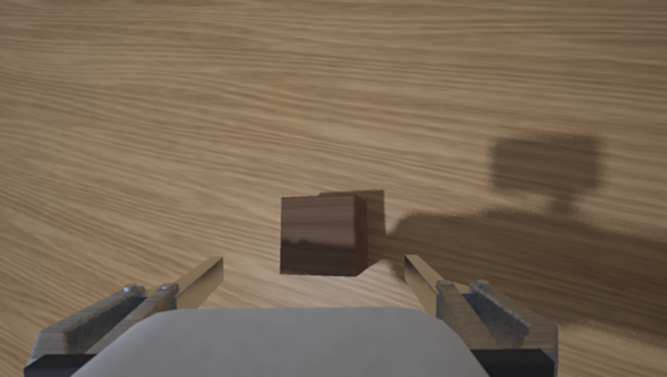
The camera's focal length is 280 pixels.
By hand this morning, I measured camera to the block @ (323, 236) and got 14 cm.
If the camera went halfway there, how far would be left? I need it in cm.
7 cm
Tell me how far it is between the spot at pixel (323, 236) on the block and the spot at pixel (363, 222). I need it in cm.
3 cm
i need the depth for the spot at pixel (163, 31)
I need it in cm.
25 cm
